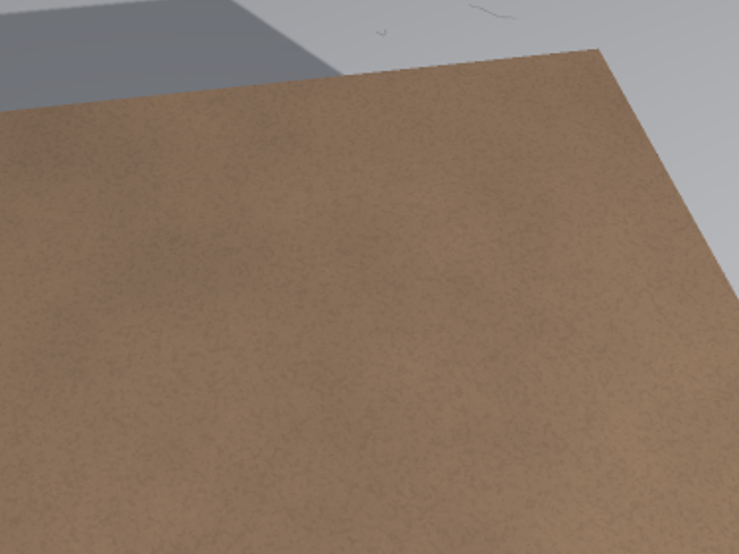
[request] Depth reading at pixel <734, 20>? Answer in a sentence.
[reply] The z-distance from the camera to pixel <734, 20> is 0.328 m.
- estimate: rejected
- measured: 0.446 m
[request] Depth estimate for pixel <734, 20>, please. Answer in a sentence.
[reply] The distance between the lens and pixel <734, 20> is 0.446 m.
